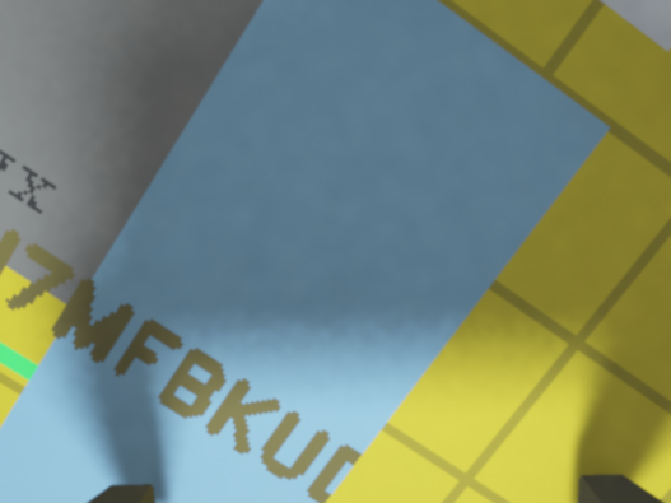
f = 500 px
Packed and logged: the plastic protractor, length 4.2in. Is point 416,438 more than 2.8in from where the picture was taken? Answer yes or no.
yes
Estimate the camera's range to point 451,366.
Close to 3.8in.
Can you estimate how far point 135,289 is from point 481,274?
That's roughly 2.6in.
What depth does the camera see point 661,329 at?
Estimated at 3.6in.
